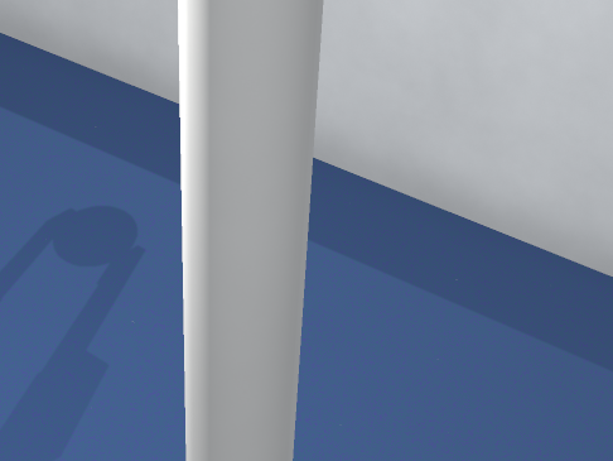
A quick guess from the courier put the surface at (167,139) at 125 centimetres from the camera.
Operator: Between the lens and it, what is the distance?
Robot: 104.3 centimetres
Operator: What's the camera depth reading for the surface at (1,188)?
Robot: 98.2 centimetres
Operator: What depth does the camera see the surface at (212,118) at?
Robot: 37.7 centimetres
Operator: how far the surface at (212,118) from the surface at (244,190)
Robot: 2.7 centimetres
